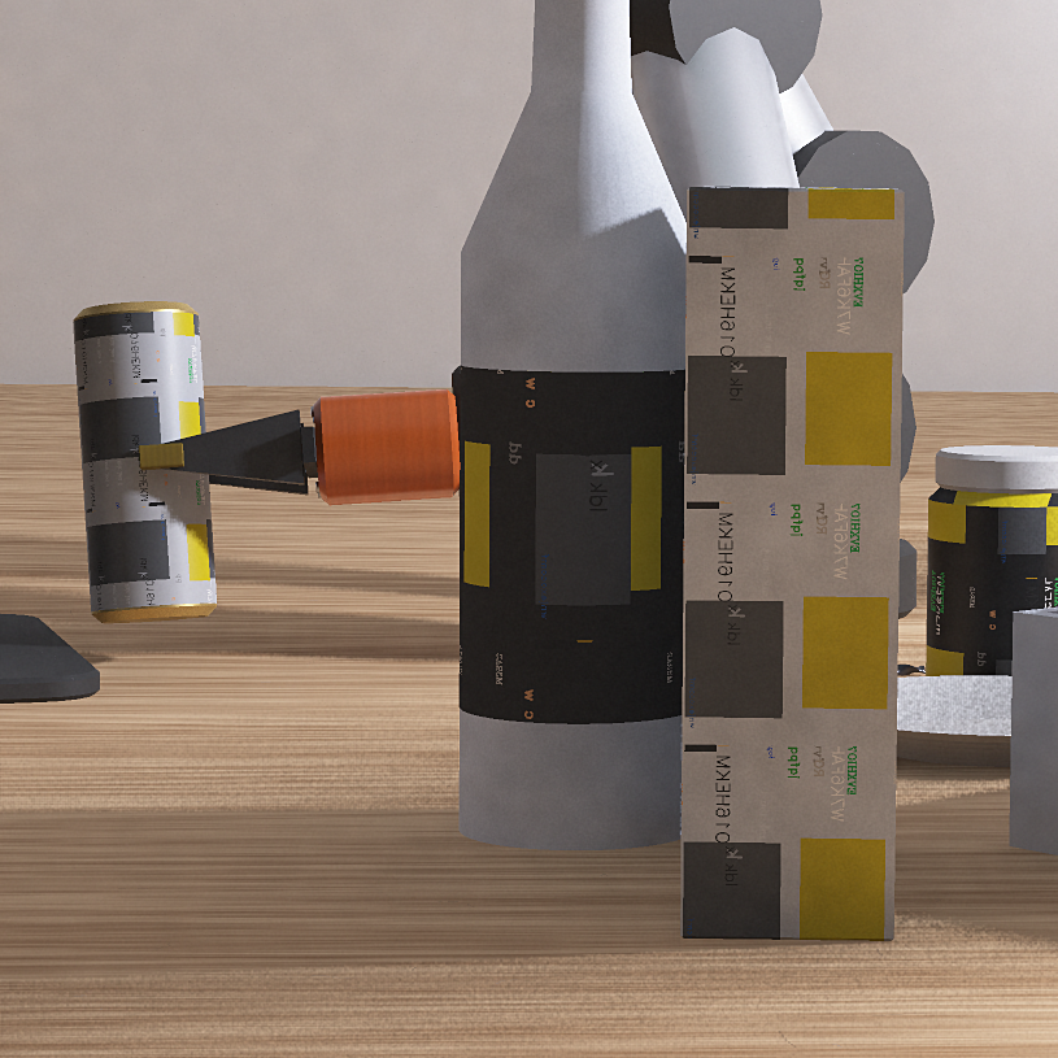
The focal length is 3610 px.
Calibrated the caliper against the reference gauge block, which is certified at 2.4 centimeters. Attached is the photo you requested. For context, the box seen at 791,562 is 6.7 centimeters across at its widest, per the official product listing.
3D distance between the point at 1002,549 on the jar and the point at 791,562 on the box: 51.6 centimeters
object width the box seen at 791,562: 6.7 centimeters
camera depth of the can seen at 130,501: 172.7 centimeters
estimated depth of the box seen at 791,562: 112.8 centimeters
